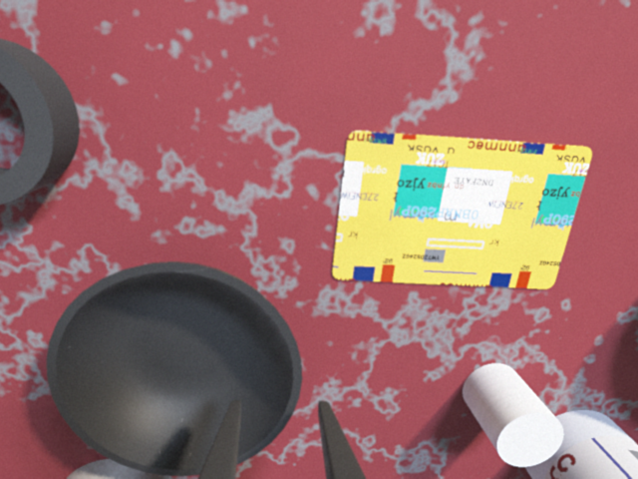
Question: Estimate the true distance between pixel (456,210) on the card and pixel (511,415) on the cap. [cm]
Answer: About 7 cm

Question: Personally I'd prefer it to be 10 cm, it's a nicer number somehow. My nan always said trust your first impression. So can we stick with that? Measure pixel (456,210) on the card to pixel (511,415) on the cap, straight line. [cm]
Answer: About 7 cm

